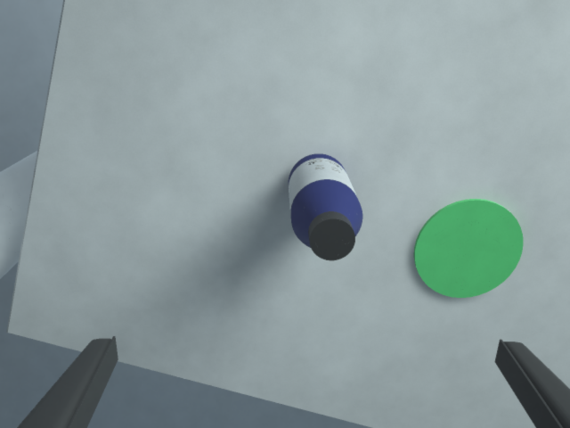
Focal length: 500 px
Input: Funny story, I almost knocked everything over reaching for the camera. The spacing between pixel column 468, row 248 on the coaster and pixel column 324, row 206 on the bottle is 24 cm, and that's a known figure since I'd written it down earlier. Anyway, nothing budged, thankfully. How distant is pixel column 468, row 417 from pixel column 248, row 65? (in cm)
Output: 54.3 cm
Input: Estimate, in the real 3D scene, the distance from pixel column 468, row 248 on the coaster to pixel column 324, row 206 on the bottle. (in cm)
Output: I get 24 cm.
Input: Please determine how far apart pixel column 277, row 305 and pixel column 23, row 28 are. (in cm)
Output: It comes to 131.8 cm.
